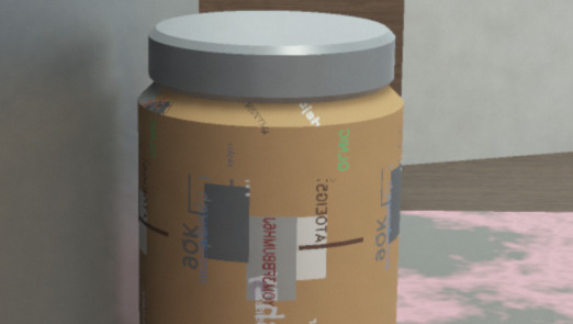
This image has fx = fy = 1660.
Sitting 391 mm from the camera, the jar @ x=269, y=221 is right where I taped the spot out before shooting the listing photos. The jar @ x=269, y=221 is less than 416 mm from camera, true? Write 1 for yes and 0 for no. 1
